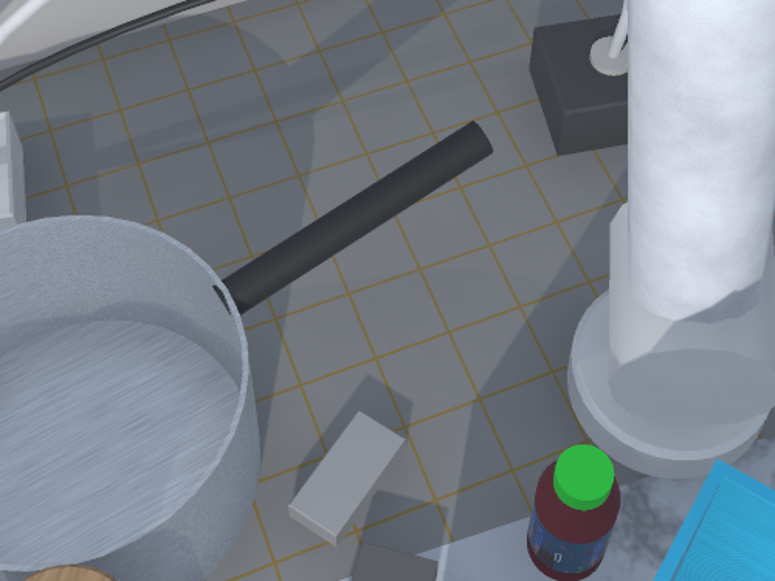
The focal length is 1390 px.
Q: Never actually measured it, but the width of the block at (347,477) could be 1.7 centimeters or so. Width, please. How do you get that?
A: Distance from the camera ≈ 79.0 cm
Endpoints: (322, 459), (373, 495)
Apparent span = √((373 − 322)² + (495 − 459)²) = 62 px
Actual span = distance from the camera × apparent span ÷ focal length = 79.0 × 62 ÷ 1390 = 3.5 cm
